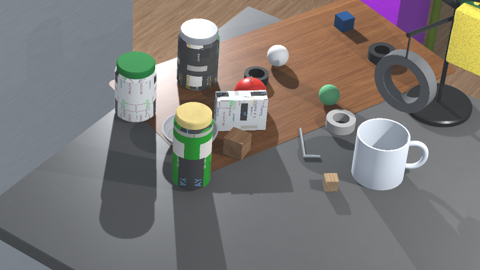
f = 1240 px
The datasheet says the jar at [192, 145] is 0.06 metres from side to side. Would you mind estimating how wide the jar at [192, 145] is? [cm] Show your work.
Actual size = 6.0 cm (your figure)
Answer: 6.0 cm
